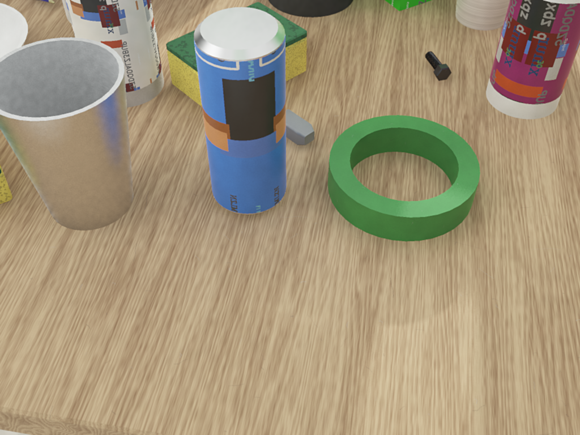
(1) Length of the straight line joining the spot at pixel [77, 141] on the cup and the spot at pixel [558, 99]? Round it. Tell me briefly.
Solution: Around 37 cm, point to point.
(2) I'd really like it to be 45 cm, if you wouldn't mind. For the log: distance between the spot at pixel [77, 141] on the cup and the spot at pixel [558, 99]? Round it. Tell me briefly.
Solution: Around 37 cm, point to point.
